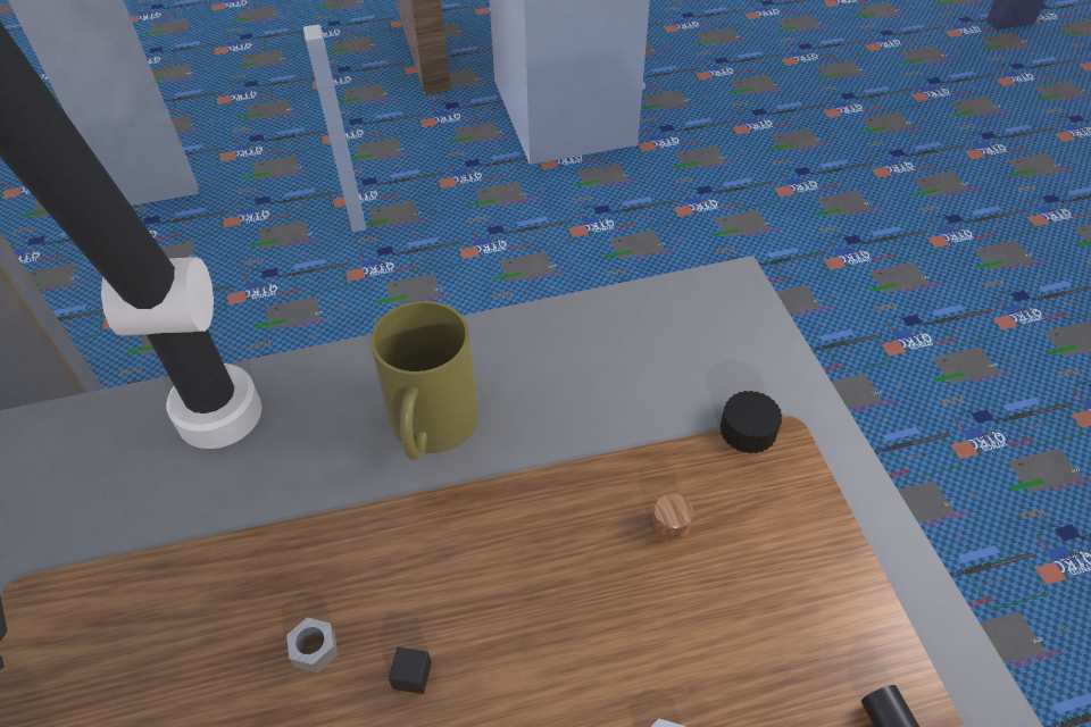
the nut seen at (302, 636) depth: 0.65 metres
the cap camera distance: 0.75 metres
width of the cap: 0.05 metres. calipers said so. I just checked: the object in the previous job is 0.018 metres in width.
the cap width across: 0.05 metres
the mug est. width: 0.08 metres
